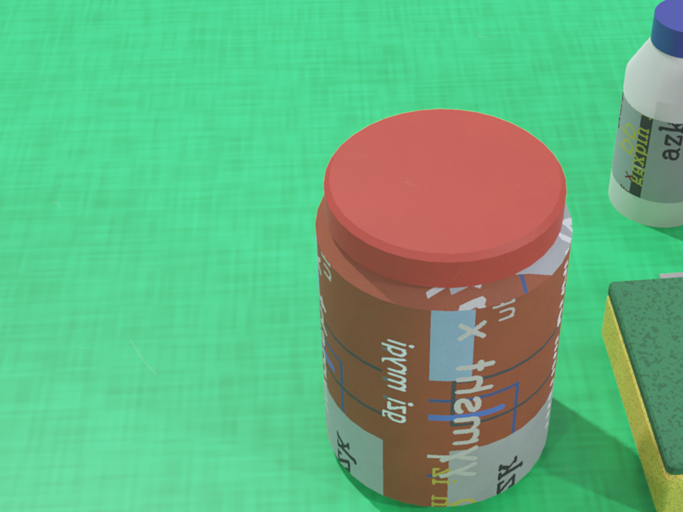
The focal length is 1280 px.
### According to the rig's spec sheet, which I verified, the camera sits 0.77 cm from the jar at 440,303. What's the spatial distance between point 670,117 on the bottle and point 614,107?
11.7 cm

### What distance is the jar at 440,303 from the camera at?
0.77 cm can't be right. It looks like about 41.2 cm.

